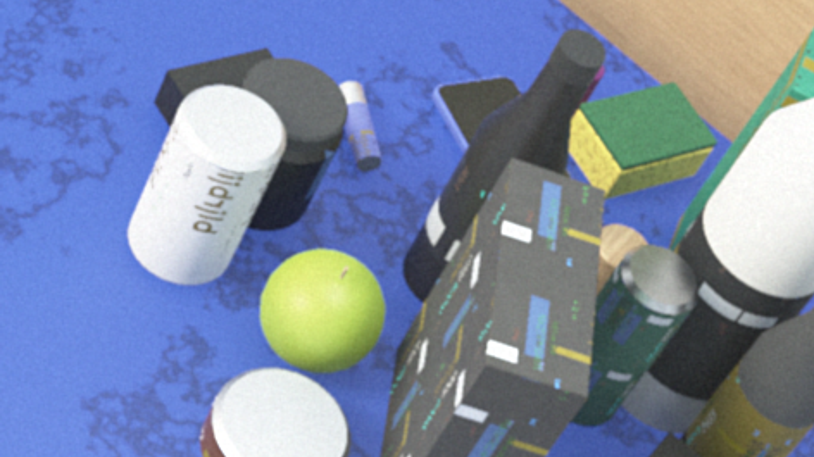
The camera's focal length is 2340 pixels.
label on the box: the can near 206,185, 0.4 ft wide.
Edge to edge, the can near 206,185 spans 0.4 ft.
